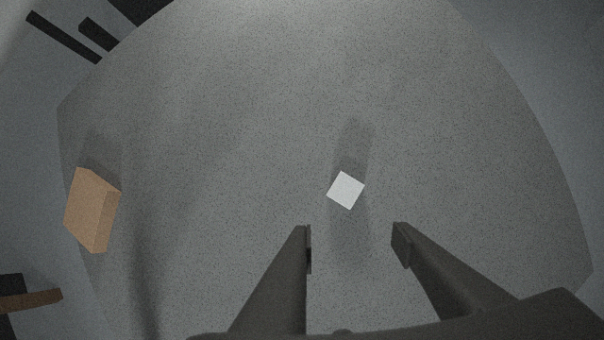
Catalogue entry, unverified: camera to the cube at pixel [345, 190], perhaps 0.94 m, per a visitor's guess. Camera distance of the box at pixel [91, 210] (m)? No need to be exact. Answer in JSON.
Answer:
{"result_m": 0.38}
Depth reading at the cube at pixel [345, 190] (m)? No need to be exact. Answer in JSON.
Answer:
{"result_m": 0.32}
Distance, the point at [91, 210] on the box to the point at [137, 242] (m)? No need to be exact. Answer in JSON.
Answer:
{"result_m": 0.11}
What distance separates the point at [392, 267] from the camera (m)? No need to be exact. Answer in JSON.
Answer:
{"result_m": 0.33}
